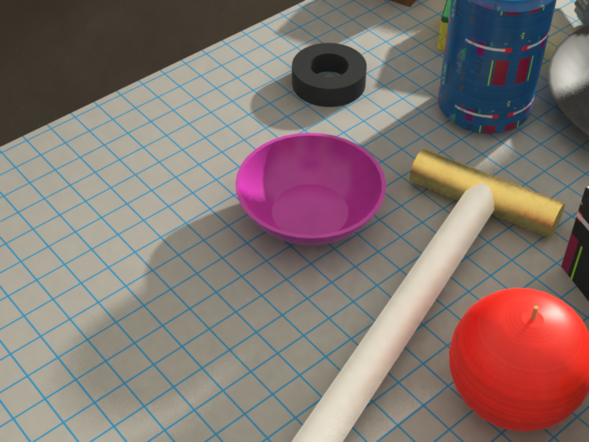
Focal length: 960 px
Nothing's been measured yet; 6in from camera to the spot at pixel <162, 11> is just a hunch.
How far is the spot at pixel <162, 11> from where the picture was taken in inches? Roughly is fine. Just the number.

38

